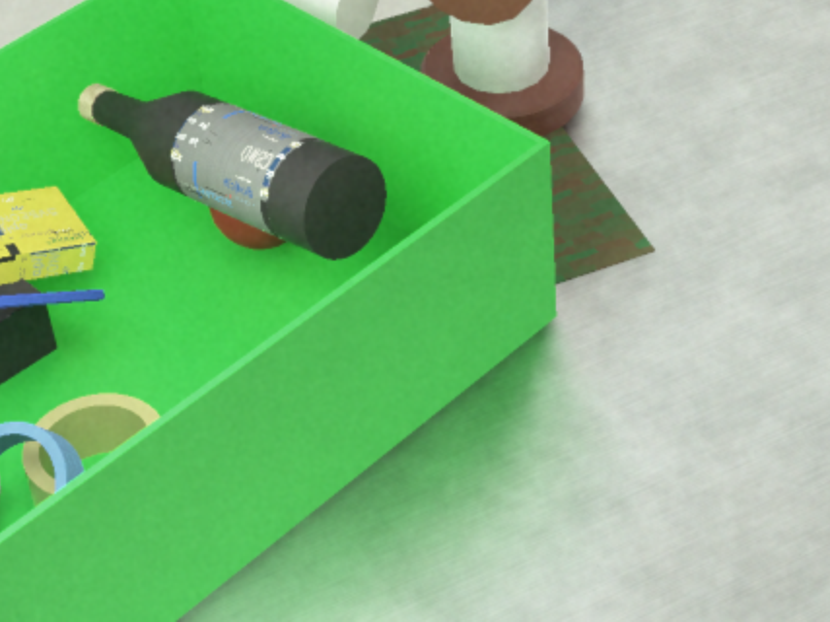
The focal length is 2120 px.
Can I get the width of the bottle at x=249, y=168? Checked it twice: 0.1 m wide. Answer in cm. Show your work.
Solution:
Physical size = 10.0 cm (your figure)
There's nothing to calculate: the width is 10.0 cm.
